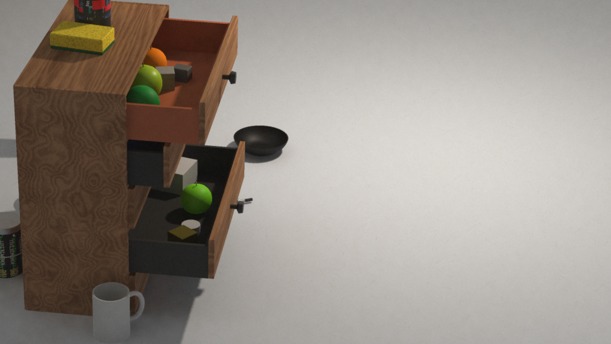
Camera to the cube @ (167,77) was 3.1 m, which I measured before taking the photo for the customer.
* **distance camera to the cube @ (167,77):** 3.1 m.
